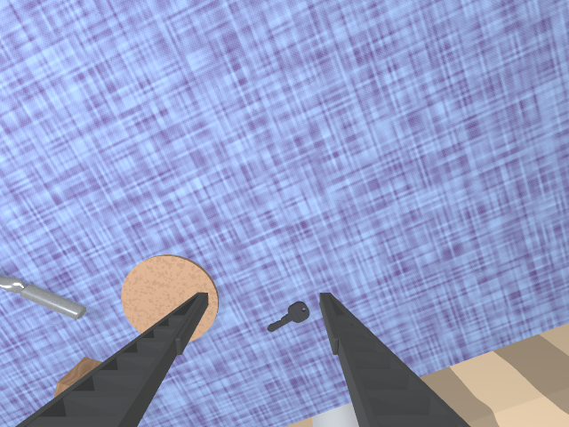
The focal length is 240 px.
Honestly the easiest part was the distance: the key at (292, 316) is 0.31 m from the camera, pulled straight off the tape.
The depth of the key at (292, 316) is 0.31 m.
